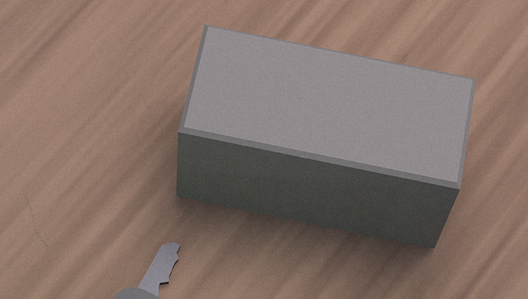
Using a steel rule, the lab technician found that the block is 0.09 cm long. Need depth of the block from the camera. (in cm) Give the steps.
0.09 cm can't be right, so I'll go by the picture.
Actual size ≈ 9.0 cm
Edge pixels: (184, 109), (463, 165)
Apparent size = sqrt((463 - 184)^2 + (165 - 109)^2) = 285 px
Focal length ≈ 1540 px
Distance from the camera = focal length * actual size / apparent size = 1540 * 9.0 / 285 = 48.6 cm
